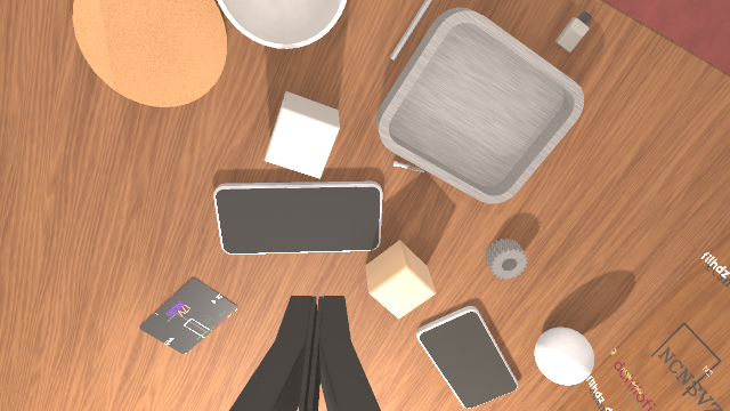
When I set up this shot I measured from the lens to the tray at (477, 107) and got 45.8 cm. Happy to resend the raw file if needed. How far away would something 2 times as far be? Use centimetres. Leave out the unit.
91.6
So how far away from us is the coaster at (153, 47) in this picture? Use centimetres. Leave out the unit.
40.7
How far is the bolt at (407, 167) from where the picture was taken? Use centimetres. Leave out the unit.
48.2
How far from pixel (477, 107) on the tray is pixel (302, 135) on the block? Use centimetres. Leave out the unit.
17.6
